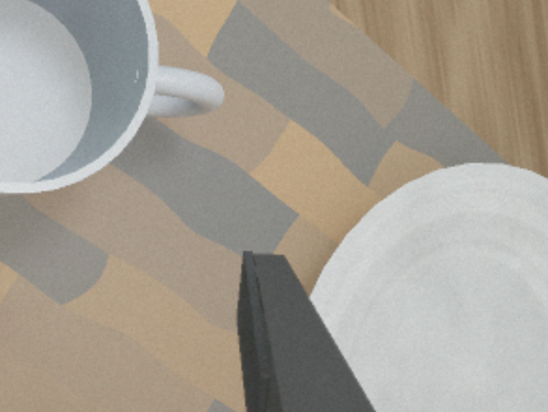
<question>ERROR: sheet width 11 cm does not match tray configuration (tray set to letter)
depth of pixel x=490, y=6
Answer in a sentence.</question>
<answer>Relative to the camera, pixel x=490, y=6 sits at a depth of 38.4 cm.</answer>
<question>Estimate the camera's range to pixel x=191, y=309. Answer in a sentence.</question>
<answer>The distance between the lens and pixel x=191, y=309 is 30.2 cm.</answer>
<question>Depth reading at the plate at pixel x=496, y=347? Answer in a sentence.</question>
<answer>Along the camera's viewing axis, the plate at pixel x=496, y=347 is 38.2 cm out.</answer>
